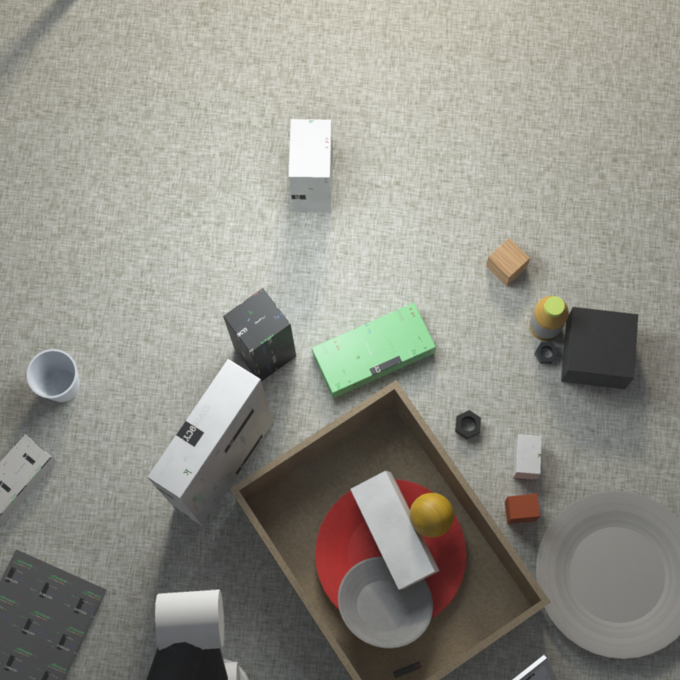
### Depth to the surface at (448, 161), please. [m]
2.32 meters

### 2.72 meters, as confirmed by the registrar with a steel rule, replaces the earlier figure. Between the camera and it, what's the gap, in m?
2.72 meters

